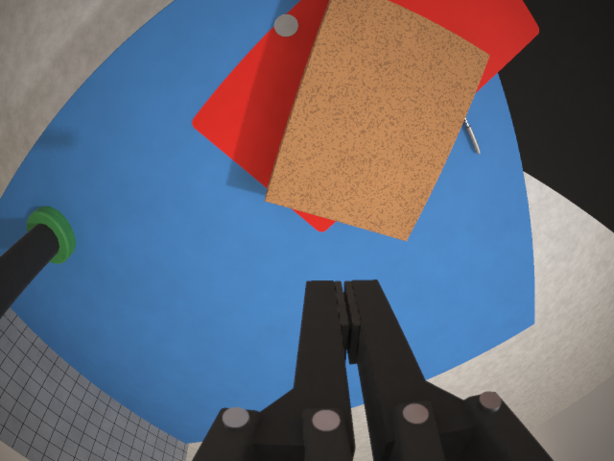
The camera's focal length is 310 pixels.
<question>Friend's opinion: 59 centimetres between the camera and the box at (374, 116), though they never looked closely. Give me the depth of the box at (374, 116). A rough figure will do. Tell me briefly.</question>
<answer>The box at (374, 116) sits about 27 centimetres away.</answer>
